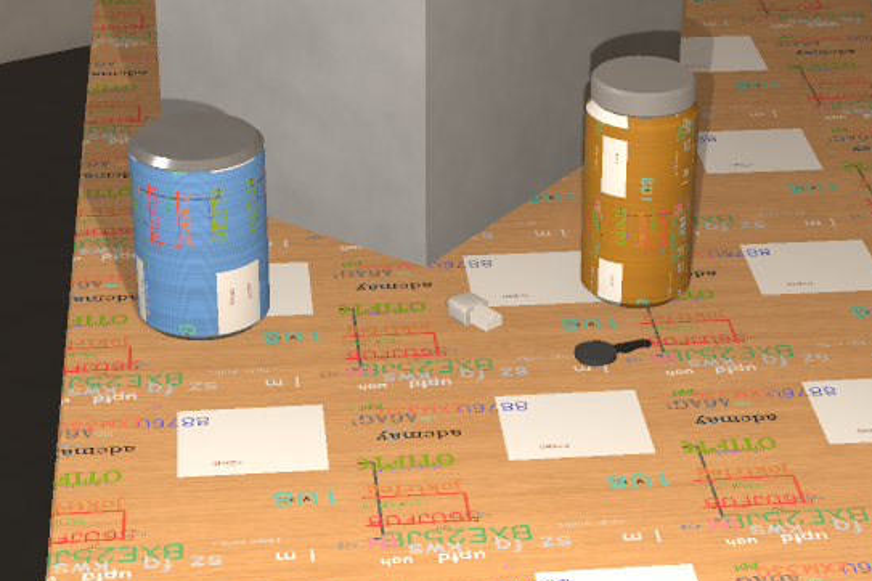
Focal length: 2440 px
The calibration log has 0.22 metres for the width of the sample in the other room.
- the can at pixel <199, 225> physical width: 0.07 metres.
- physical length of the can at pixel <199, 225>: 0.13 metres.
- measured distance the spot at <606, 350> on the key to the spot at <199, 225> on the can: 0.23 metres.
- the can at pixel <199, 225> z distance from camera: 1.32 metres.
